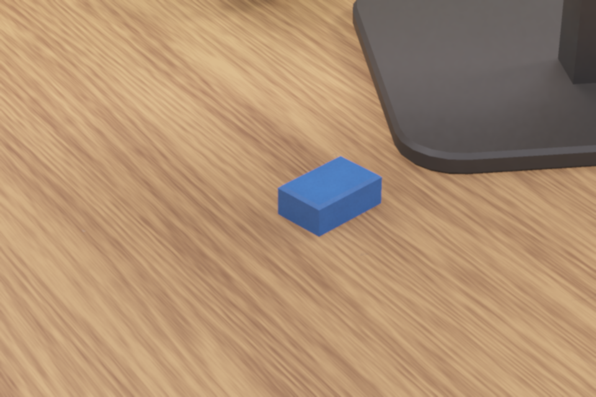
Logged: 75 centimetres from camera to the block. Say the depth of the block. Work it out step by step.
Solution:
Depth = 75.0 cm, as given
There's nothing to calculate: the depth is 75.0 cm.
